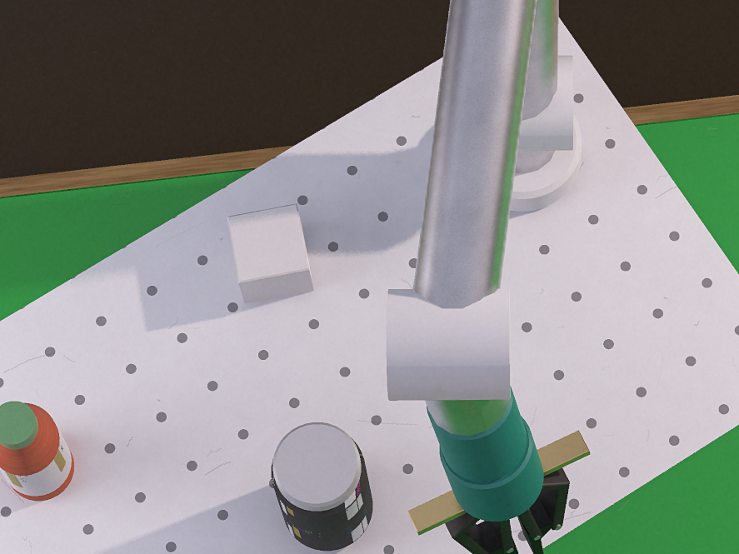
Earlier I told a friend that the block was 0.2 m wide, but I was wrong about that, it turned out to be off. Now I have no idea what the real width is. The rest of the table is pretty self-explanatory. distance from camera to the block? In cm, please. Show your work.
Physical span ≈ 5.0 cm
Opposite edges: (235, 260), (305, 246)
Span in the image = sqrt((305 - 235)^2 + (260 - 246)^2) = 71 px
Focal length ≈ 3160 px
Depth = focal length * physical span / span in the image = 3160 * 5.0 / 71 = 222.5 cm
